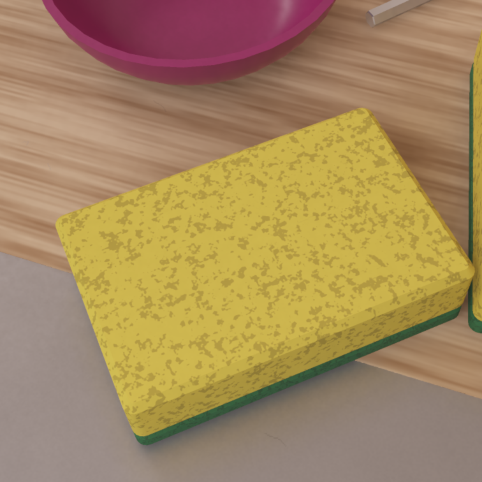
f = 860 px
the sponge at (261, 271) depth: 22.3 cm
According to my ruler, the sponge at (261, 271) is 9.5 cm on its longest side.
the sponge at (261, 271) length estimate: 9.5 cm
